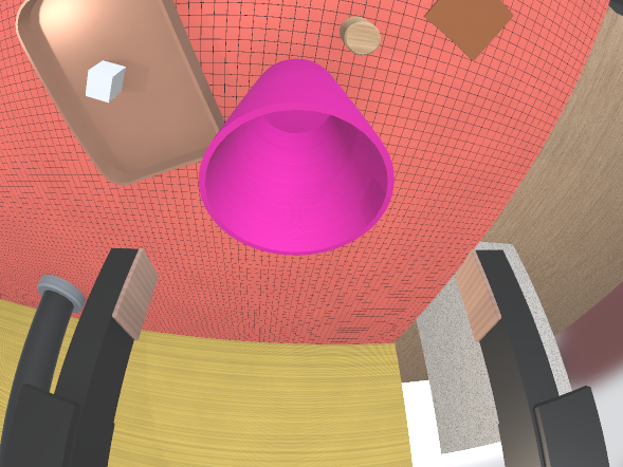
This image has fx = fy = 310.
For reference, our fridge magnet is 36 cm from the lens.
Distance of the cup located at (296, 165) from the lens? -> The cup located at (296, 165) sits 20.1 cm from the camera.
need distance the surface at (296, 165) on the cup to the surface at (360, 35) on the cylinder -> The vector from the surface at (296, 165) on the cup to the surface at (360, 35) on the cylinder has a length of 9.3 cm.
